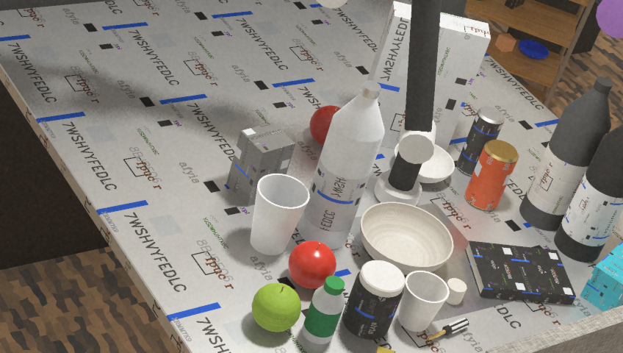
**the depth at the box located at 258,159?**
Approx. 2.06 metres

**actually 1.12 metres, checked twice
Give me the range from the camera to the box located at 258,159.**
1.12 metres

